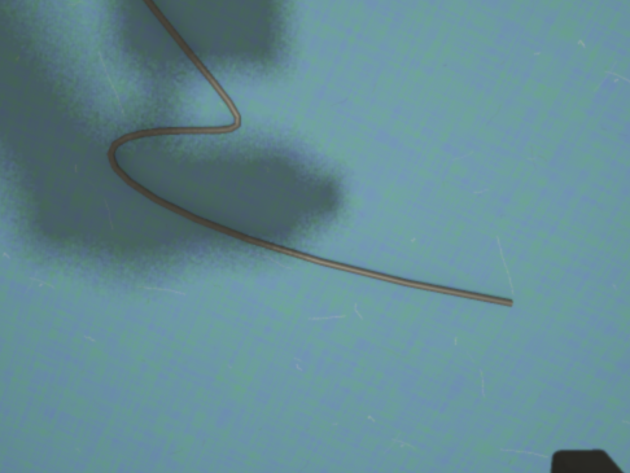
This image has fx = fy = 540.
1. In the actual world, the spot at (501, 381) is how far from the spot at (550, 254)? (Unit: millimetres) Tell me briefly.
That's roughly 97 mm.
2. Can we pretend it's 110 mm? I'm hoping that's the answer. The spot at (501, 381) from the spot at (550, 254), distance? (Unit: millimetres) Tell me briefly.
About 97 mm.
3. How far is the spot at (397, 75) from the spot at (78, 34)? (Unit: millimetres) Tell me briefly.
Around 205 mm.
